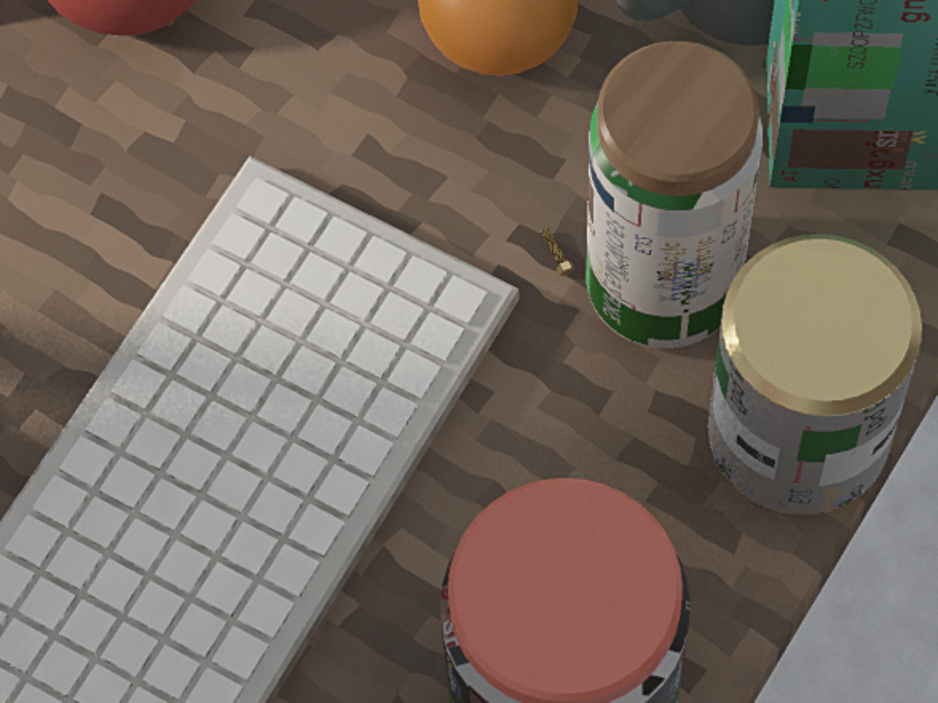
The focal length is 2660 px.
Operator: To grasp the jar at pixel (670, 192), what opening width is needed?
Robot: 6.2 cm
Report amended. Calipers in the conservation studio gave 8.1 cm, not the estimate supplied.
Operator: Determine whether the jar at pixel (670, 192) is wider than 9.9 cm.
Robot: no
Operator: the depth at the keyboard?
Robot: 136.3 cm
